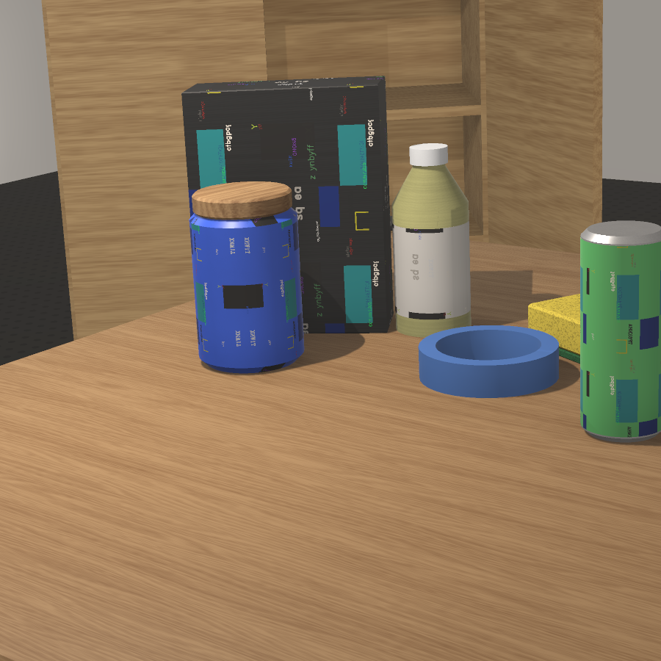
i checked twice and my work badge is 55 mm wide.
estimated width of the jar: 80 mm.
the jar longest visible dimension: 145 mm.
